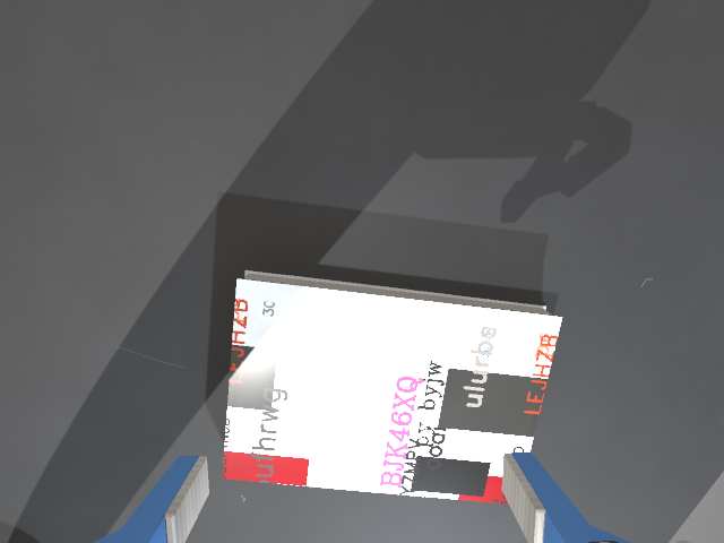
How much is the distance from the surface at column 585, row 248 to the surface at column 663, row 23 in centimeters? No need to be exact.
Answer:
12
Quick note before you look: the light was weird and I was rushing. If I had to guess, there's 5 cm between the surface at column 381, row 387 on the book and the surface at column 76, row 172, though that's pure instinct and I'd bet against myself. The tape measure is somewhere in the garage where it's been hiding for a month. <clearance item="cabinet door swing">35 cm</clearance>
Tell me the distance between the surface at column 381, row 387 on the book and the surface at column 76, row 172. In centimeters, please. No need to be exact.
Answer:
20
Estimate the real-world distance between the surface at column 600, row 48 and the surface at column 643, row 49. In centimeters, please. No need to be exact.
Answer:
2
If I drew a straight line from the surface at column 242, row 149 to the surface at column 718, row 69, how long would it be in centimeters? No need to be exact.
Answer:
26
